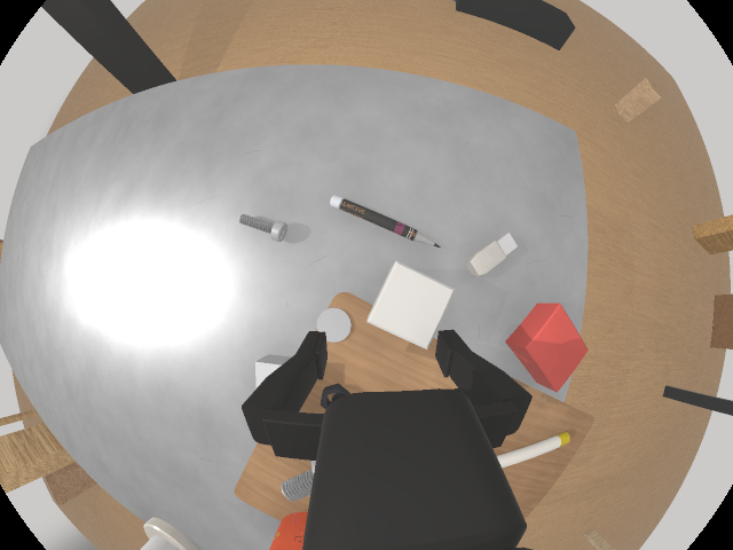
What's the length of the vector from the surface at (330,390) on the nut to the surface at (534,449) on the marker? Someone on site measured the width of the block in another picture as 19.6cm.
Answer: Roughly 18.9cm
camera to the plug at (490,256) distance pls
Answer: Roughly 17.5cm
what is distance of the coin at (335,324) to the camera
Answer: Roughly 18.4cm
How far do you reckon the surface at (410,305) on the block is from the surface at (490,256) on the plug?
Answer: Roughly 7.7cm
